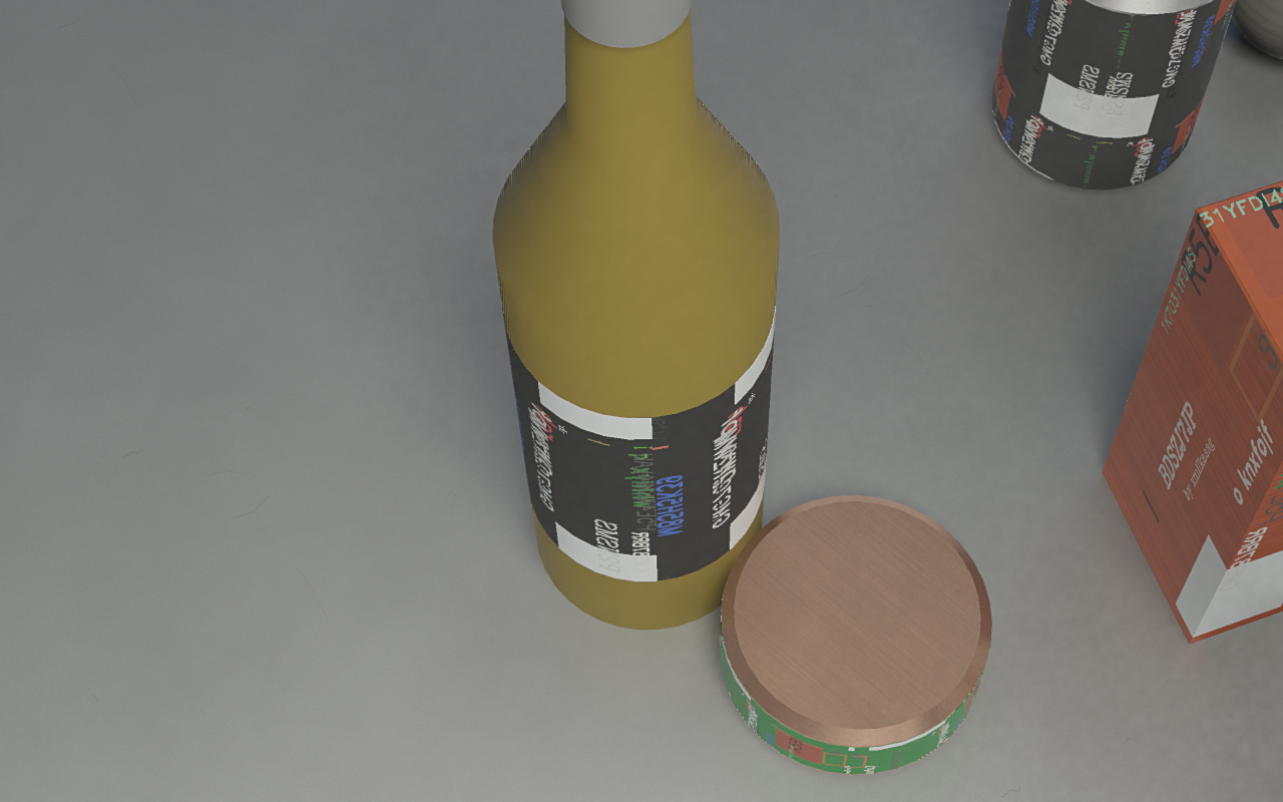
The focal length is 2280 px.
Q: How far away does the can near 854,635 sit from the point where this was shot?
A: about 70.8 cm
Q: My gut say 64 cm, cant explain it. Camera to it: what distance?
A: about 70.8 cm
